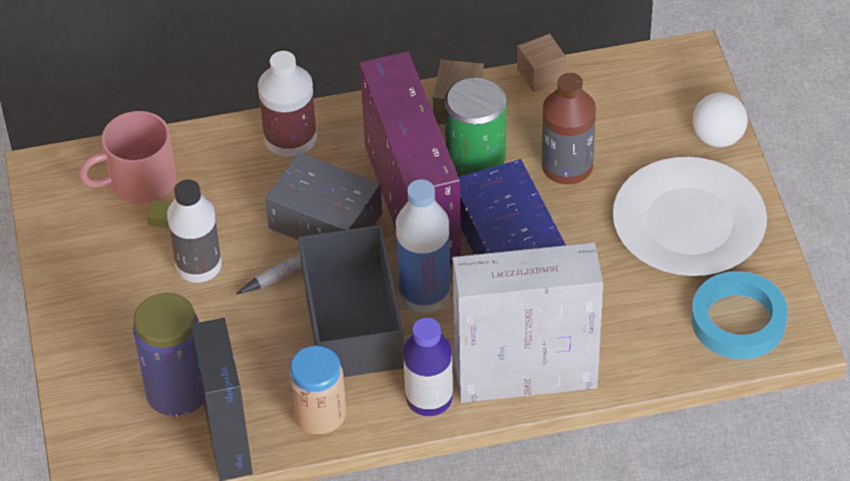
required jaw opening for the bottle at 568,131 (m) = 0.06
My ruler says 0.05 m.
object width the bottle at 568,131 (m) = 0.05
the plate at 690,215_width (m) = 0.15
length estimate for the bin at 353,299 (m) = 0.14
